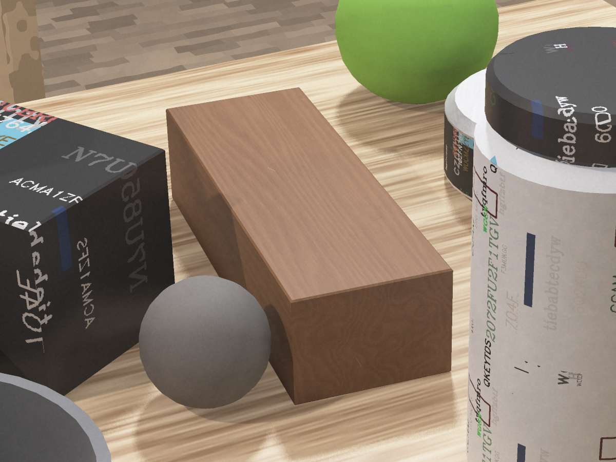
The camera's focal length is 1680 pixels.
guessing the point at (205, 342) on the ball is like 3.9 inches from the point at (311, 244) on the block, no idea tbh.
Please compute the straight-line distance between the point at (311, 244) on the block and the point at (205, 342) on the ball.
Around 2.3 inches
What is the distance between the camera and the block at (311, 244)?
Around 22 inches
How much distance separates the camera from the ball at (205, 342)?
Around 20.5 inches
